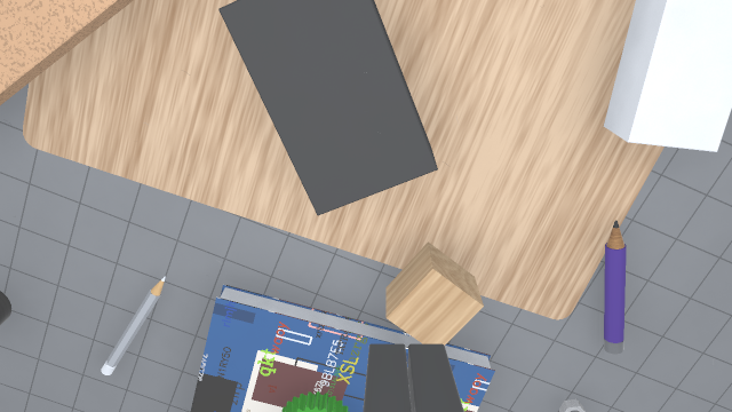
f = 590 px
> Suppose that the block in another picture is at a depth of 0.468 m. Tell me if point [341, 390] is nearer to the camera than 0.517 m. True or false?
True
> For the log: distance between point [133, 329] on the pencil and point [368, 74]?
Just about 0.257 m.
